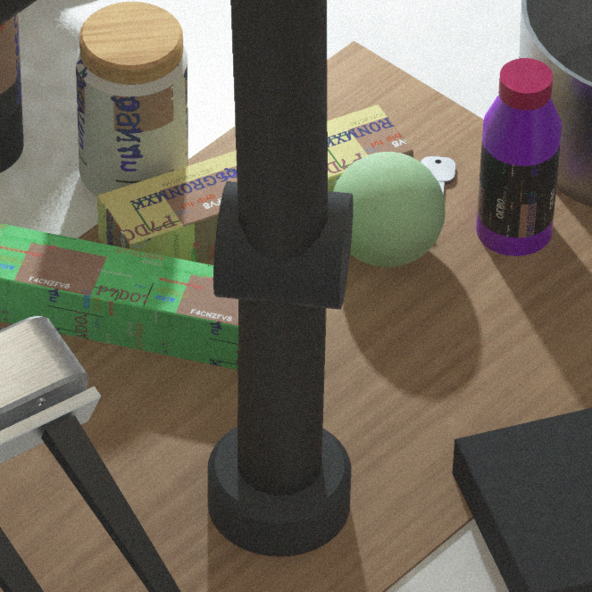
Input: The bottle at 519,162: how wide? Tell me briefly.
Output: 0.04m or so.
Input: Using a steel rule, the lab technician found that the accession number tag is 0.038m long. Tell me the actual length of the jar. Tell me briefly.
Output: Somewhere around 0.11m.
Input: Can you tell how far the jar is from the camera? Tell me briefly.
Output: Approximately 2.15m.
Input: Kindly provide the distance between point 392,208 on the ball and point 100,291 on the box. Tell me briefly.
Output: My estimate is 0.17m.
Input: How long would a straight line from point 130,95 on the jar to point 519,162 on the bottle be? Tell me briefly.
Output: ~0.22m
